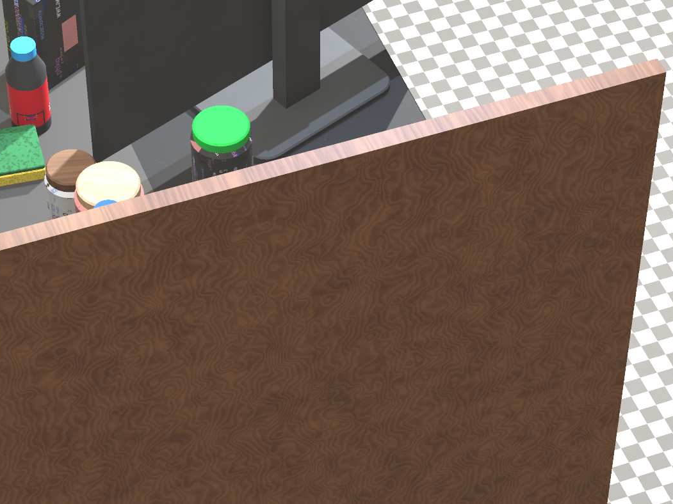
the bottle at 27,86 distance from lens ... 3.17 m.
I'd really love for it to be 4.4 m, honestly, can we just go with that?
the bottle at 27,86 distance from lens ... 3.17 m.
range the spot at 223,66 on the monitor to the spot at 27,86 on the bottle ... 0.24 m.
